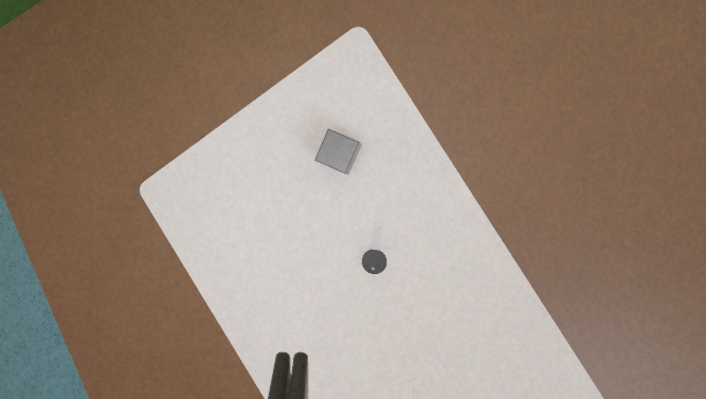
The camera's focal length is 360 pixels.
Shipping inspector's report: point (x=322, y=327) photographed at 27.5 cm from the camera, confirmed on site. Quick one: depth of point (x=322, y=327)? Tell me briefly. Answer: In camera coordinates, point (x=322, y=327) has a depth of 27.5 cm.
